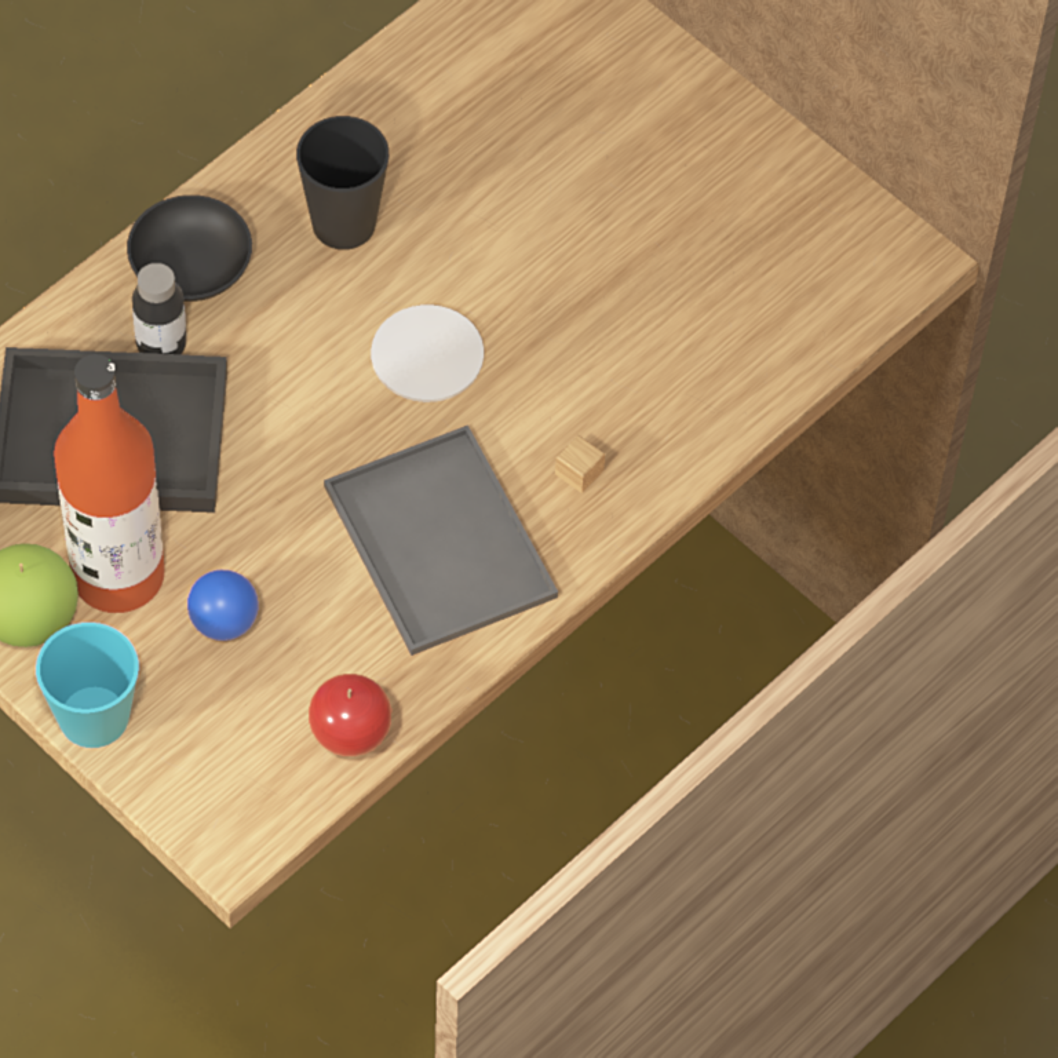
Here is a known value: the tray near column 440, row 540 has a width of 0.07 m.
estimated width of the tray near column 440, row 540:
0.07 m.
